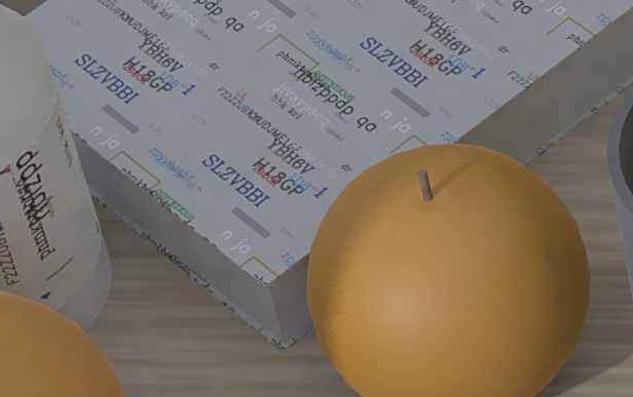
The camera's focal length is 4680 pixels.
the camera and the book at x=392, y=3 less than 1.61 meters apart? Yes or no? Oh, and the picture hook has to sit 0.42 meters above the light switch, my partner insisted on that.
yes
